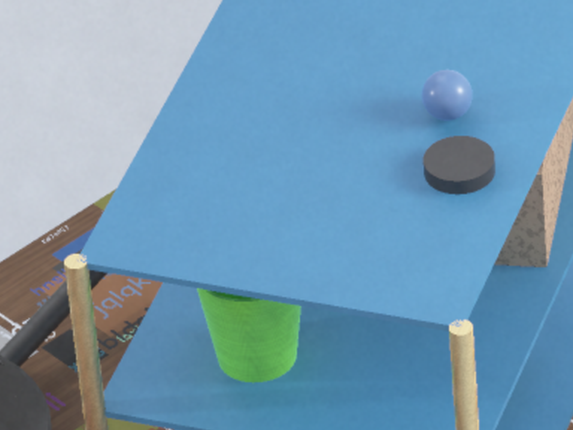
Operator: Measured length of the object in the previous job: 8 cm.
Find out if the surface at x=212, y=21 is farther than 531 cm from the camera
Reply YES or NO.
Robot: NO
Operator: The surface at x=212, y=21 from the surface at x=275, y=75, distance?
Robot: That's roughly 9 cm.
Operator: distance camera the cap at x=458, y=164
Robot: I'd estimate 416 cm.
